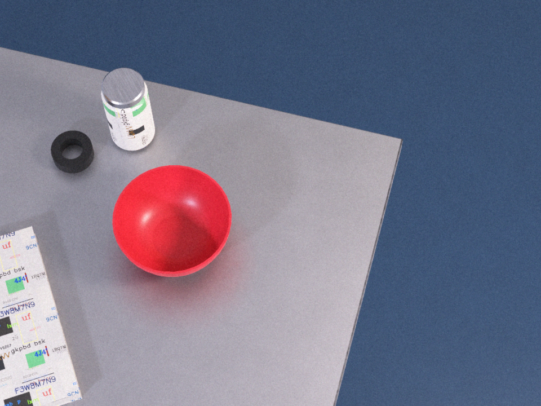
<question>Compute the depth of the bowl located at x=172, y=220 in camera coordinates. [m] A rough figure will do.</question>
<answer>Approximately 1.8 m.</answer>
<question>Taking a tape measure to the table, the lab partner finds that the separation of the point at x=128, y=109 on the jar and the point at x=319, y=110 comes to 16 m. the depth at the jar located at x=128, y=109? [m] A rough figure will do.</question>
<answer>Approximately 1.8 m.</answer>
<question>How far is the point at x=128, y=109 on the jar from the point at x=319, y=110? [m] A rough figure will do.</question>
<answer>16 m can't be right. It looks like about 1.2 m.</answer>
